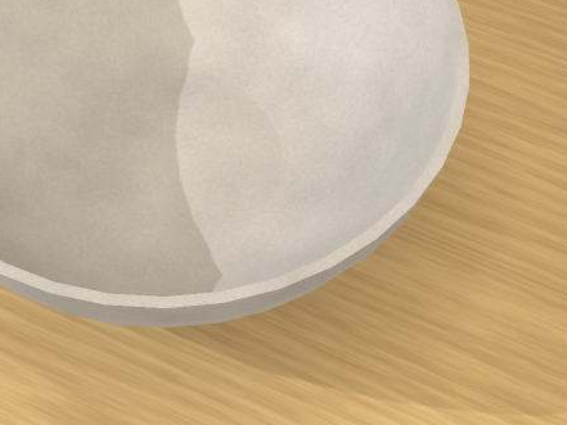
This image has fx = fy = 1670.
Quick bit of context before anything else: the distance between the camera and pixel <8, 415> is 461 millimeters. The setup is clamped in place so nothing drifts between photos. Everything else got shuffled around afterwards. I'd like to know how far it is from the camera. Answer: 461 millimeters
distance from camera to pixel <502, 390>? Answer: 470 millimeters
